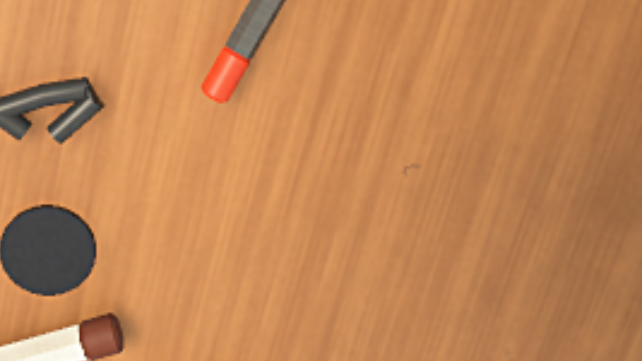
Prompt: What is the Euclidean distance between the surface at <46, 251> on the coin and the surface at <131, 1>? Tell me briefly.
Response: About 2.7 inches, straight-line.

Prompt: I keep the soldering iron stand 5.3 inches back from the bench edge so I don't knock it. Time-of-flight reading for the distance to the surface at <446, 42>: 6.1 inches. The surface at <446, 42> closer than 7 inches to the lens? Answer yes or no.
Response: yes

